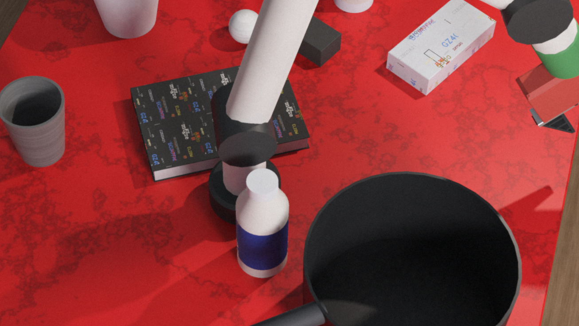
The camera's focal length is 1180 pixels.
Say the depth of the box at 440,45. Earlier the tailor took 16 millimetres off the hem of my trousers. Close to 1350 millimetres.
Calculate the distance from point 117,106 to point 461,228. 416 millimetres or so.
